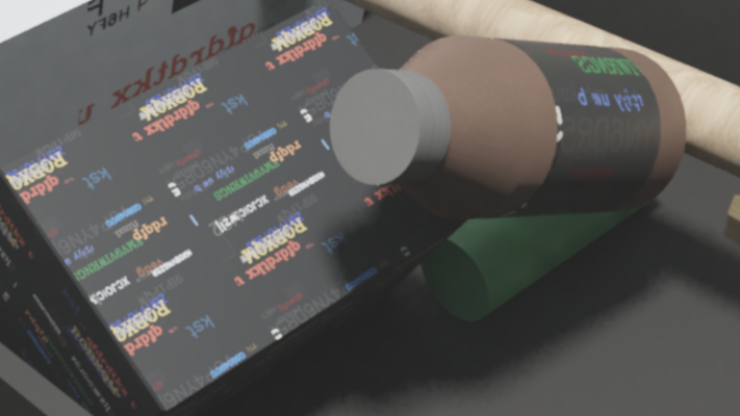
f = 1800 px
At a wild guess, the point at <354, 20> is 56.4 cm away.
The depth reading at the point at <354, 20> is 73.7 cm.
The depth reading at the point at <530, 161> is 47.9 cm.
